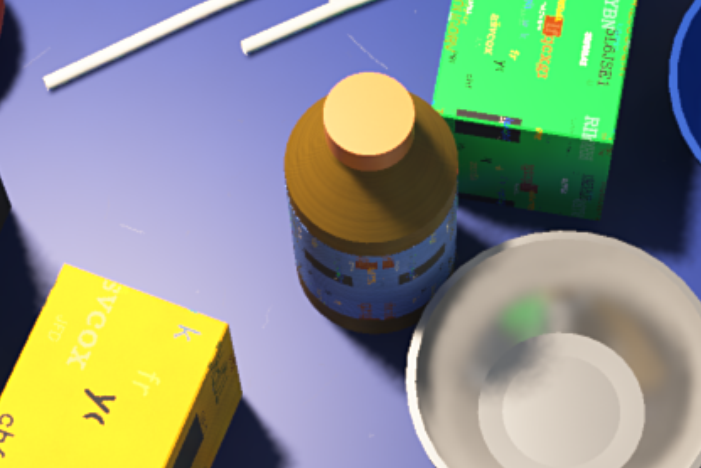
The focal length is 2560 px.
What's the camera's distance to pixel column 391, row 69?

994 millimeters

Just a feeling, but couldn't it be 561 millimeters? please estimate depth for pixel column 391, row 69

994 millimeters

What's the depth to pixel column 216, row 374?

886 millimeters

